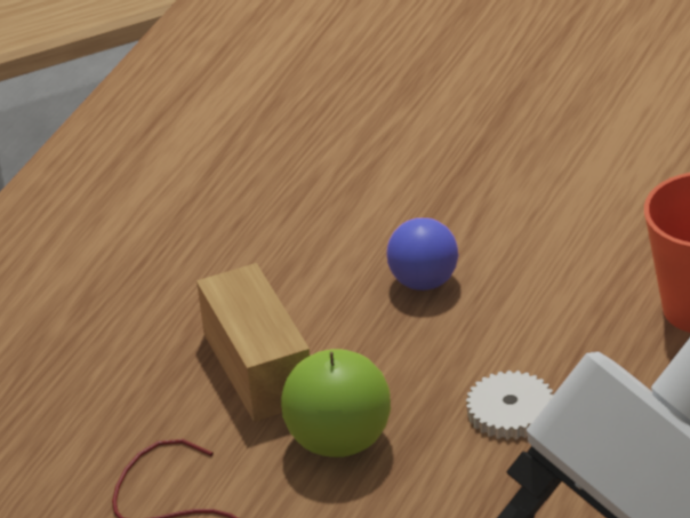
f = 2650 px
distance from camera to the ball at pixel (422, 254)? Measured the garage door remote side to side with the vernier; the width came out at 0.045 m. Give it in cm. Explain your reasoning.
Actual size ≈ 4.9 cm
Opposite edges: (386, 254), (457, 254)
Size in the image = 457 - 386 = 71 px
Distance = focal length * actual size / size in the image = 2650 * 4.9 / 71 = 182.9 cm
